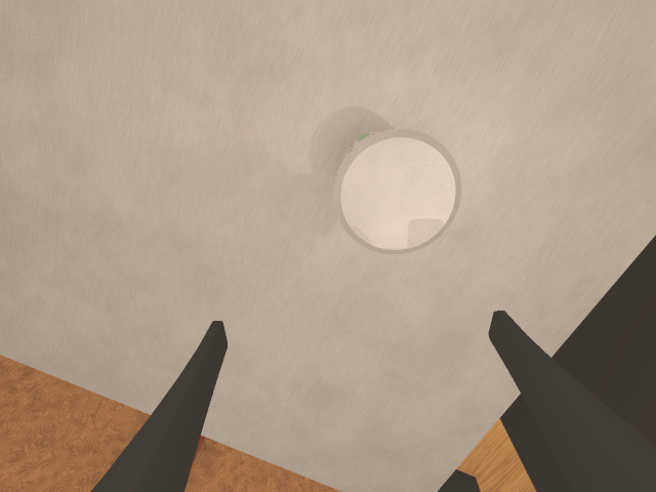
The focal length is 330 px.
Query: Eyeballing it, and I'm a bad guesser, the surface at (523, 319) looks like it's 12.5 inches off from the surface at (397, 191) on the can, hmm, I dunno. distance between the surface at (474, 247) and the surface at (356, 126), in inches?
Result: 5.9
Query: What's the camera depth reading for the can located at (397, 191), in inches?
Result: 6.6
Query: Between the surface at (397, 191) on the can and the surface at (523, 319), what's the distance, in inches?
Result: 9.3
